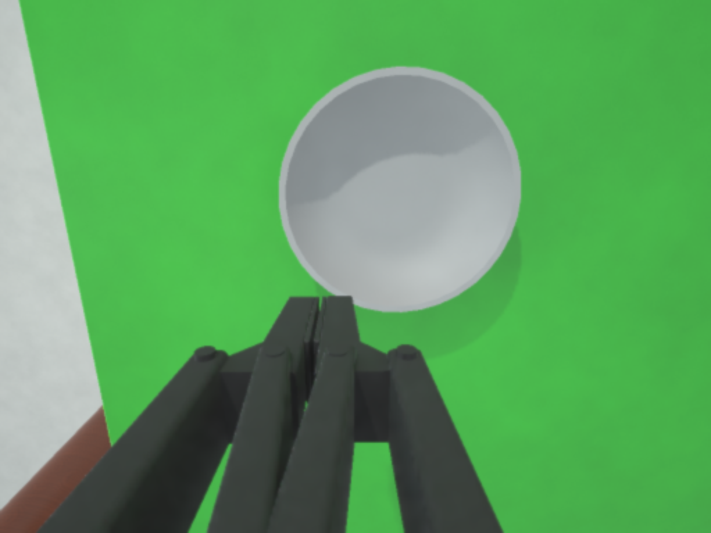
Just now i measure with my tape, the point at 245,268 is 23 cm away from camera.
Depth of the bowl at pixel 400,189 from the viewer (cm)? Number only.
21.3
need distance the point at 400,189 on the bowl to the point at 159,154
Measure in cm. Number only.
13.3
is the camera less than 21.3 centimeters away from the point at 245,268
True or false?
false
